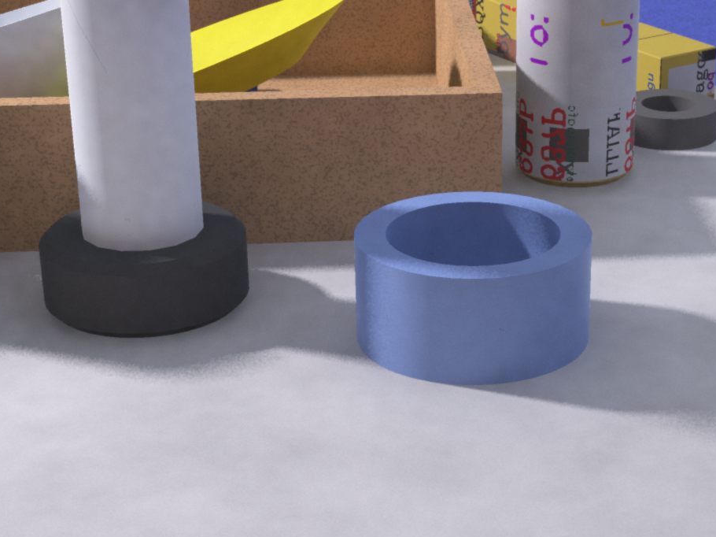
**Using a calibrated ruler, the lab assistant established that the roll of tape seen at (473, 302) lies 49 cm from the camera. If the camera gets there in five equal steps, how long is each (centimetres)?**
9.8

